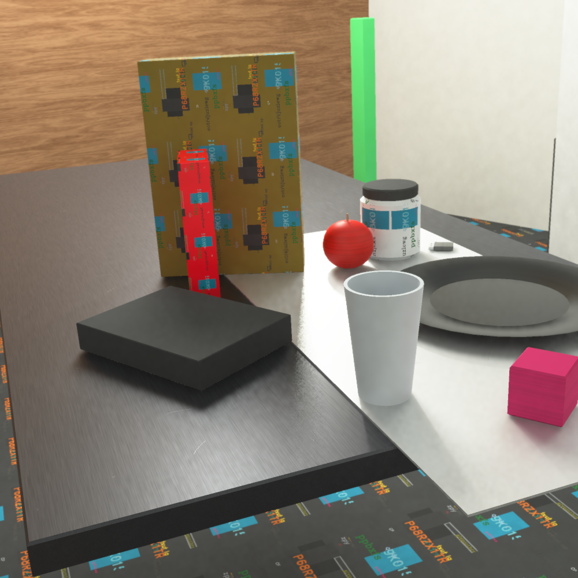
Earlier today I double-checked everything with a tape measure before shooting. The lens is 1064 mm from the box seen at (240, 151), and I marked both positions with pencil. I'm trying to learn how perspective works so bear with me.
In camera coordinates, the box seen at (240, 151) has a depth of 1064 mm.
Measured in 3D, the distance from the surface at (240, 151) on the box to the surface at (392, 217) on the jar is 239 mm.
